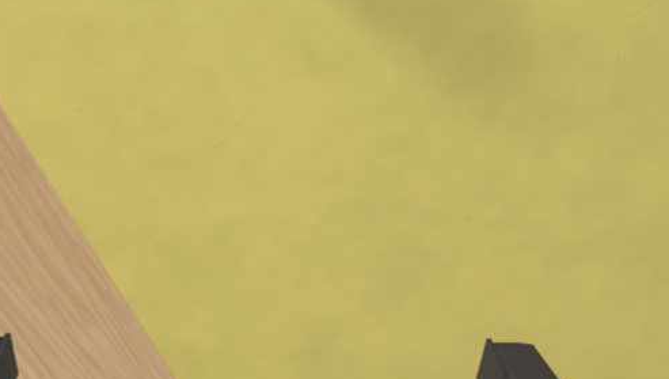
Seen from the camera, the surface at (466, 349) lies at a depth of 66 centimetres.
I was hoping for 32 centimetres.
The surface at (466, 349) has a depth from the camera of 66 centimetres.
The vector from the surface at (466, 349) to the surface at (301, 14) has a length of 36 centimetres.
